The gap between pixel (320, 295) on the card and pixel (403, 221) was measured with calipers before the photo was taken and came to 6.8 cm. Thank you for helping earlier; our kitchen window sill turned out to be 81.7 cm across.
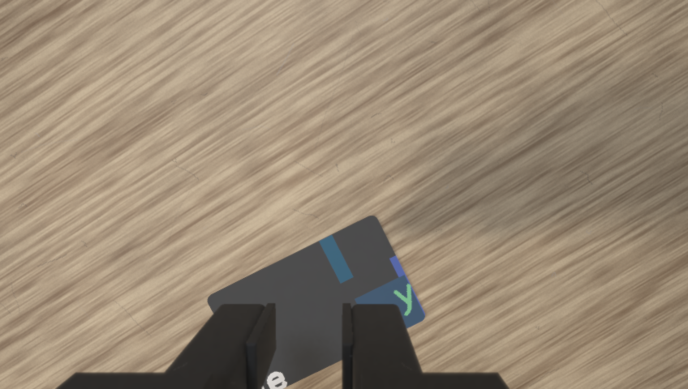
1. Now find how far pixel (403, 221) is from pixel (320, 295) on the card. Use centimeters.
6.8 cm
